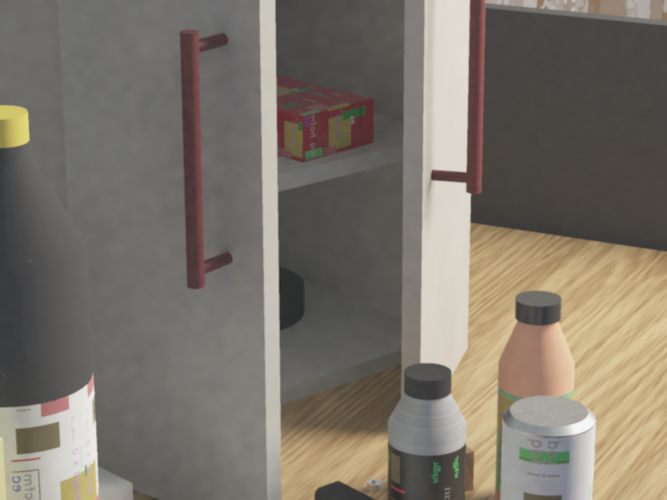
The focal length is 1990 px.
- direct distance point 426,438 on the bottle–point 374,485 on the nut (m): 0.12
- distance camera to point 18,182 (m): 1.078
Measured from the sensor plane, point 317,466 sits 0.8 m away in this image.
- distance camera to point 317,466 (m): 0.8
